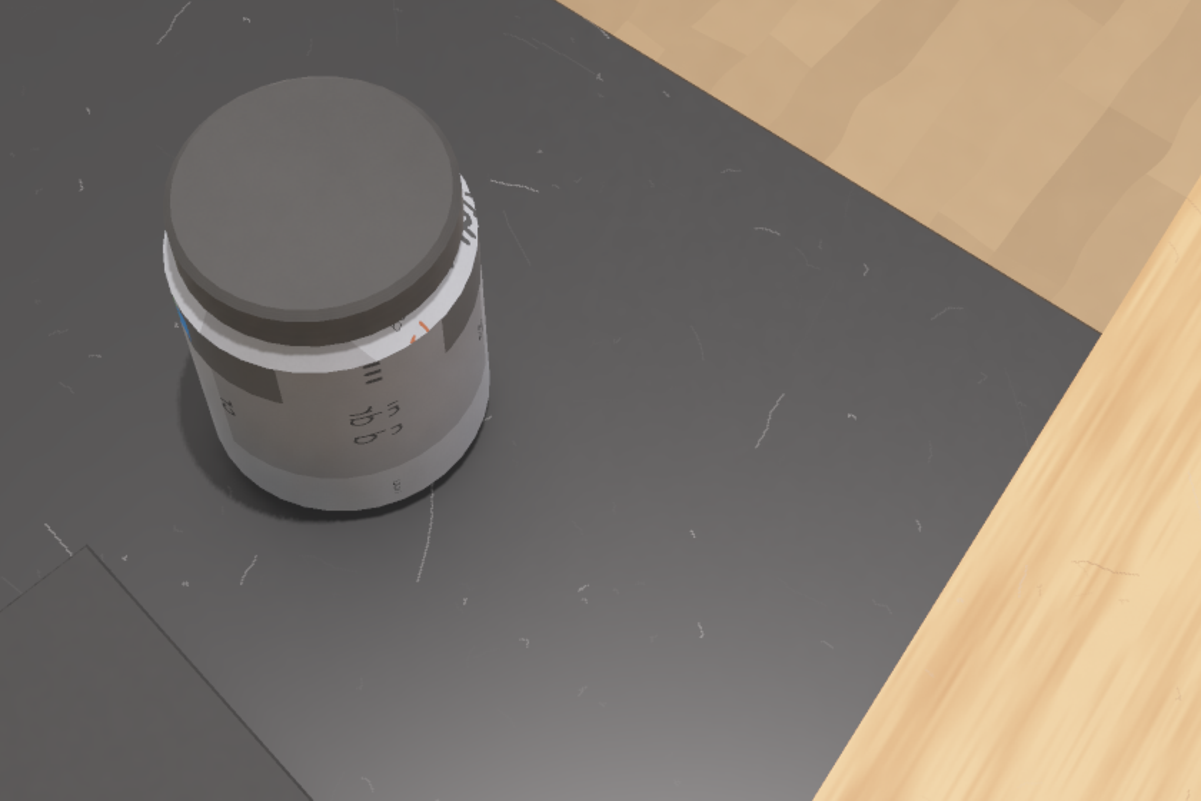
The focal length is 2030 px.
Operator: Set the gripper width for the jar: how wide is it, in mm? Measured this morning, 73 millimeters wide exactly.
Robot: 73 millimeters
